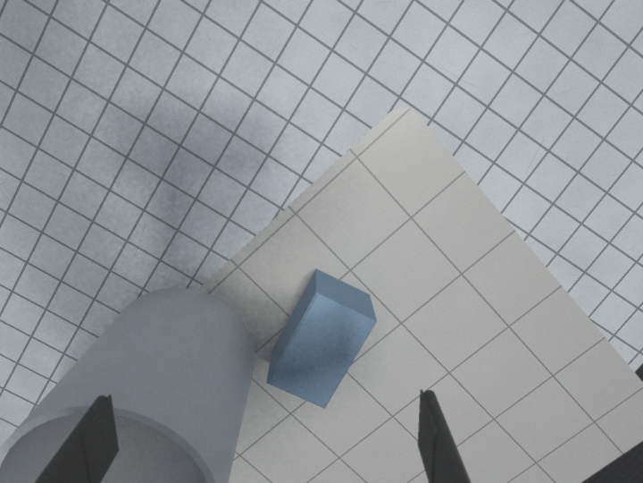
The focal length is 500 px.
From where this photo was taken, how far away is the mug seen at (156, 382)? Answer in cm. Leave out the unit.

19.4

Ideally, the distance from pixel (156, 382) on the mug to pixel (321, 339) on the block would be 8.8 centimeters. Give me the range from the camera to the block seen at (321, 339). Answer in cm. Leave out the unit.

24.9

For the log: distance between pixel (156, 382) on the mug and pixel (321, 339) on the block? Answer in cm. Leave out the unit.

8.5

